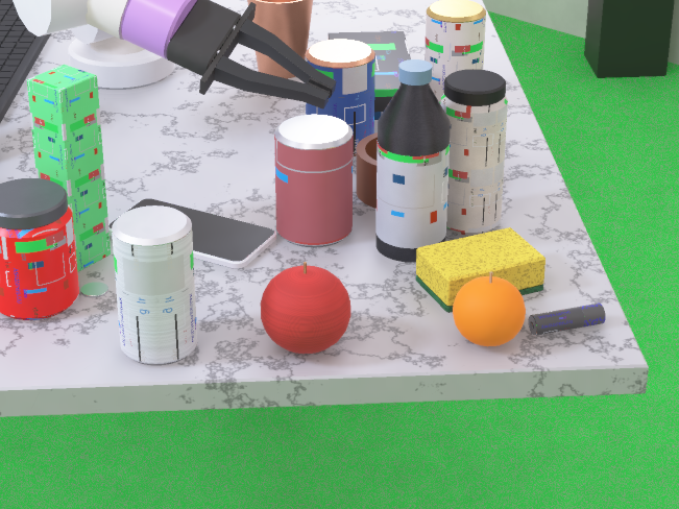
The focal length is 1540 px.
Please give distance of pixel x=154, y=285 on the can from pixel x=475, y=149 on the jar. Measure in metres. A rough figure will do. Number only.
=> 0.4
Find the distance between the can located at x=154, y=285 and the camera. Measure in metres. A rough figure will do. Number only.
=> 1.3
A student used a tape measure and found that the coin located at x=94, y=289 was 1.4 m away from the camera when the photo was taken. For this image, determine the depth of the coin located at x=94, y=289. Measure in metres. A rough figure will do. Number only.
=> 1.4
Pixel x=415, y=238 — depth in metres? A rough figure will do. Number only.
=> 1.4
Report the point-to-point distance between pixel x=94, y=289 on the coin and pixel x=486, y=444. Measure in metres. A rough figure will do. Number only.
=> 1.3
